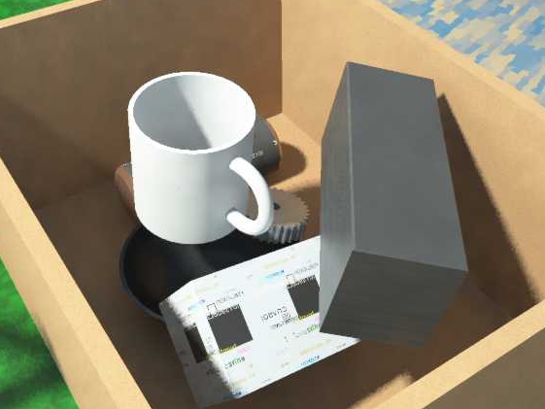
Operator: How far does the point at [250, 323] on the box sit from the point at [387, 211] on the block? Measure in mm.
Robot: 105 mm
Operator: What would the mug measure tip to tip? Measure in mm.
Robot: 116 mm
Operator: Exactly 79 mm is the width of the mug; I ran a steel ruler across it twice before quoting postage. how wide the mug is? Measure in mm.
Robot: 79 mm
